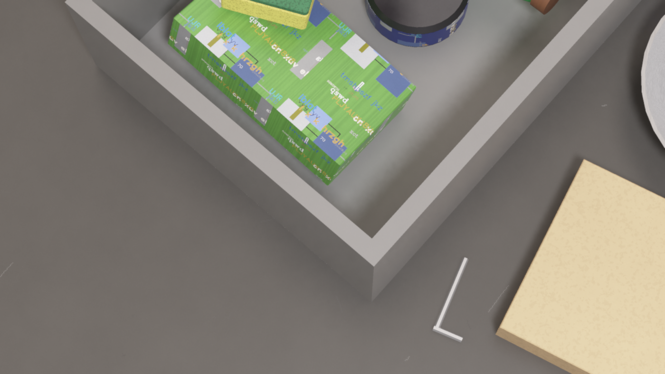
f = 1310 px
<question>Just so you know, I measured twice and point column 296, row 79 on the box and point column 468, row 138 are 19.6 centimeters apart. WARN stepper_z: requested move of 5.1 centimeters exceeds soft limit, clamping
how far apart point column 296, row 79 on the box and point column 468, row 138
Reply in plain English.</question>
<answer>Between point column 296, row 79 on the box and point column 468, row 138, the distance is 19.6 centimeters.</answer>
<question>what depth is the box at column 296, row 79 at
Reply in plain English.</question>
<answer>The range from the camera to the box at column 296, row 79 is 130.4 centimeters.</answer>
